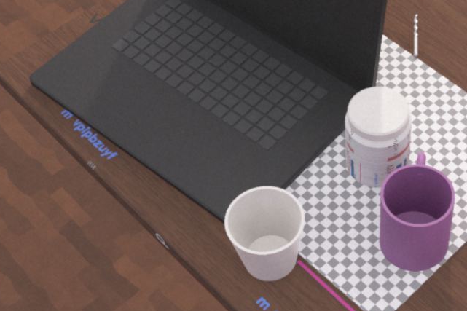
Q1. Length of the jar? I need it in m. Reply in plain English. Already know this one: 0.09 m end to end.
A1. Along its longest axis, the jar measures 0.09 m.

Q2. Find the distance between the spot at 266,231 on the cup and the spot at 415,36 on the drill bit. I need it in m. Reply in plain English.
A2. The distance from the spot at 266,231 on the cup to the spot at 415,36 on the drill bit is 0.26 m.

